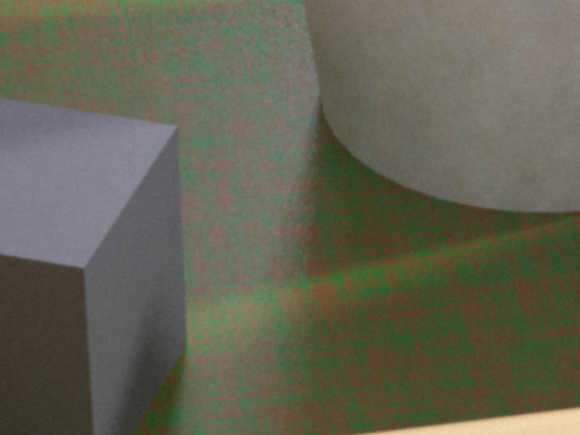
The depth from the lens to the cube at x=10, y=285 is 565 mm.
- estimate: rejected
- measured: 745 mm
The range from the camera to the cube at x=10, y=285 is 745 mm.
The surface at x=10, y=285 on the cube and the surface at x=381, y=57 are 96 mm apart.
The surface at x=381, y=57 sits 814 mm from the camera.
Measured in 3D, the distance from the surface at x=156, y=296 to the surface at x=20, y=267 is 37 mm.
